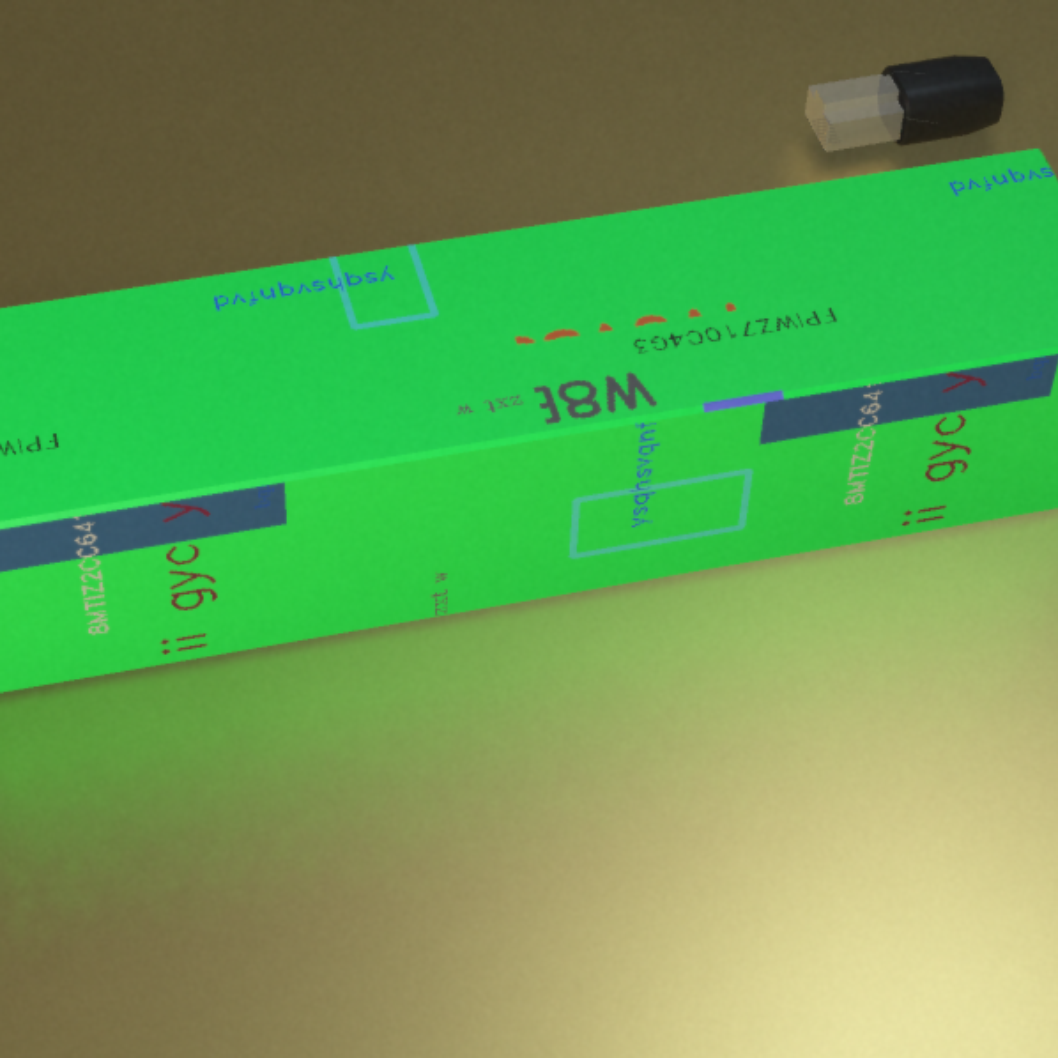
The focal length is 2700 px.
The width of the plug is 15mm.
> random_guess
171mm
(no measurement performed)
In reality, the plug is 15mm wide.
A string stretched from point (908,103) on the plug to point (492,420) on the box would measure 139mm.
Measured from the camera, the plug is 503mm away.
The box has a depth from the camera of 411mm.
